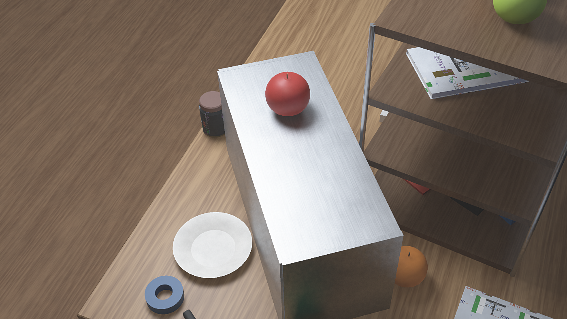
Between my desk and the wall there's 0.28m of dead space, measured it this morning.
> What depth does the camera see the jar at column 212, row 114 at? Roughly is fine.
~1.45m.
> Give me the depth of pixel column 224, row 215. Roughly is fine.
~1.35m.
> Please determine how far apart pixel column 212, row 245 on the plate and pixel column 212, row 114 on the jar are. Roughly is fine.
~0.3m.
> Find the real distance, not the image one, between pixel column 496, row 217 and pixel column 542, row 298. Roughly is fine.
~0.18m.
